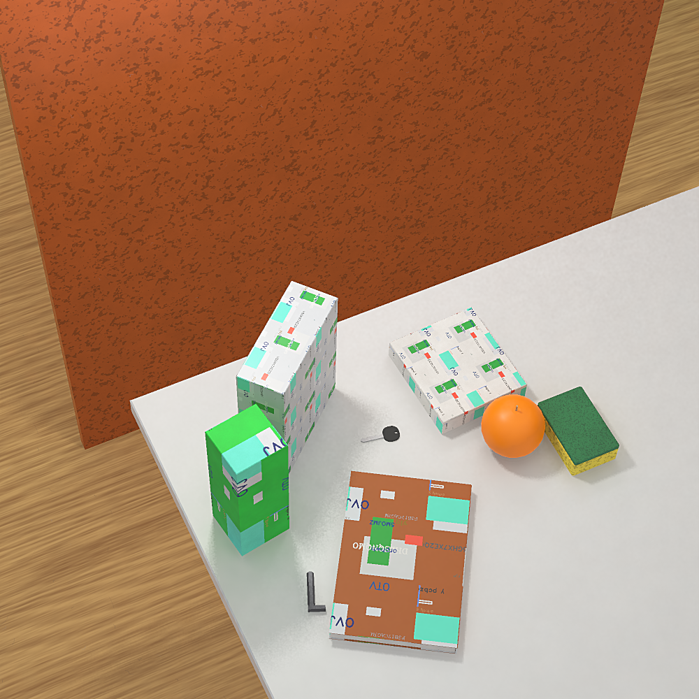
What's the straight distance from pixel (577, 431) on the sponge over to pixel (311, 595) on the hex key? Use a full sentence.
As the crow flies, pixel (577, 431) on the sponge to pixel (311, 595) on the hex key is 0.41 meters.
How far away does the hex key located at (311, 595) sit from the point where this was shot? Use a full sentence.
The camera is separated from the hex key located at (311, 595) by 1.97 meters.
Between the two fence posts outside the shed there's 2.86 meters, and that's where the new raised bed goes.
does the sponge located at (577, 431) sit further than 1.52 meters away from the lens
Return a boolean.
True
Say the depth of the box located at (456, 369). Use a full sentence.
The range from the camera to the box located at (456, 369) is 2.14 meters.
